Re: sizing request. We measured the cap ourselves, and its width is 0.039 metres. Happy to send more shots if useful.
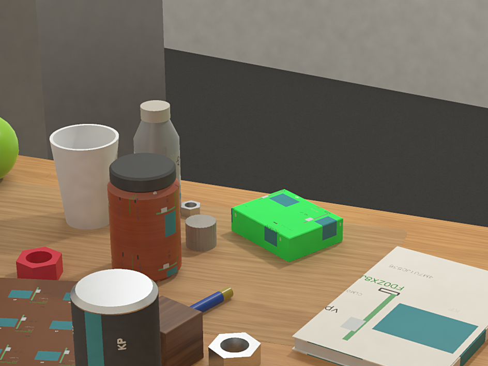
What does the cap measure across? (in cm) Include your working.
Physical span ≈ 3.9 cm, as given
So the width is 3.9 cm.
